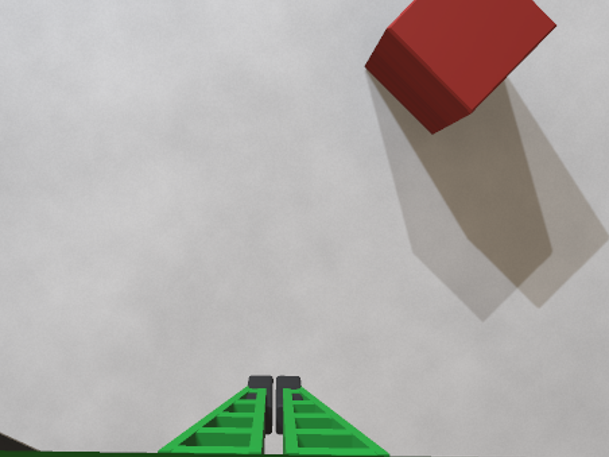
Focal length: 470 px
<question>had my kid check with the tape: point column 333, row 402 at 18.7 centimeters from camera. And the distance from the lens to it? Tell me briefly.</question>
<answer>It's 18.7 centimeters away.</answer>
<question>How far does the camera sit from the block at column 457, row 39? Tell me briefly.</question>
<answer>That's 15 centimeters.</answer>
